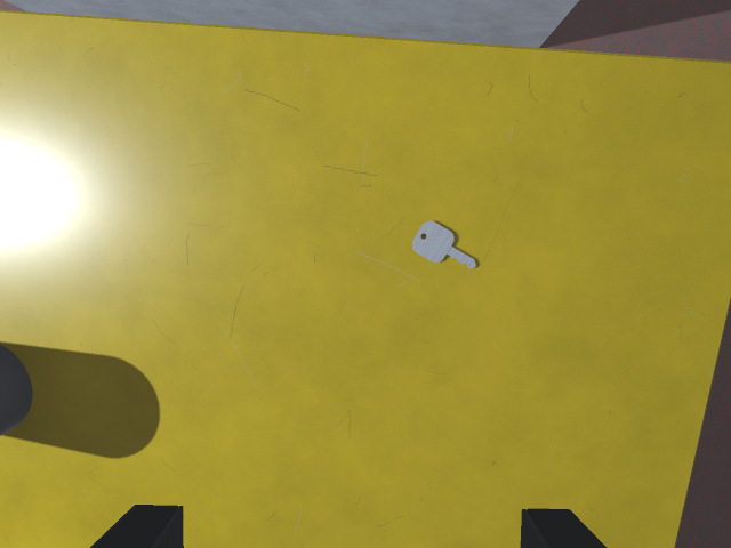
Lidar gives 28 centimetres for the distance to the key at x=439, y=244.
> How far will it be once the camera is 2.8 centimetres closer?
25.2 centimetres
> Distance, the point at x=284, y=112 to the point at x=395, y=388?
Approx. 17.4 centimetres
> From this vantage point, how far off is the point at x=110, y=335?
Approx. 31.2 centimetres
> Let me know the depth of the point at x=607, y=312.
Approx. 27.9 centimetres
